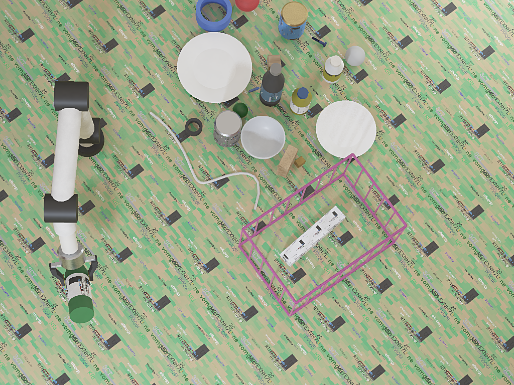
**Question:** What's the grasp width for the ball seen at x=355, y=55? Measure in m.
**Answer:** I'd put it at 0.06 m.

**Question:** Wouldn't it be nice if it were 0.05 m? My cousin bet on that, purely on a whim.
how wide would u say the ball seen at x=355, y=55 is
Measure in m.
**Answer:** Somewhere near 0.06 m.

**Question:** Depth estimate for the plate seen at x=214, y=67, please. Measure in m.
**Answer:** The plate seen at x=214, y=67 sits about 3.68 m away.

